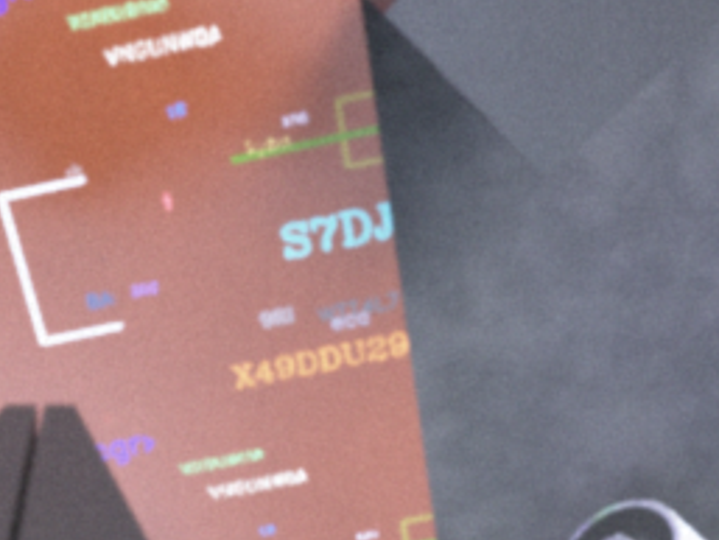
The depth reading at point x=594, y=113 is 15.8 centimeters.
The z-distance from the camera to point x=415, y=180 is 19.1 centimeters.
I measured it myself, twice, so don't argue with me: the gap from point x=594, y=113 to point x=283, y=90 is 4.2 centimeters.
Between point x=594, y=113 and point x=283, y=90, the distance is 4.2 centimeters.
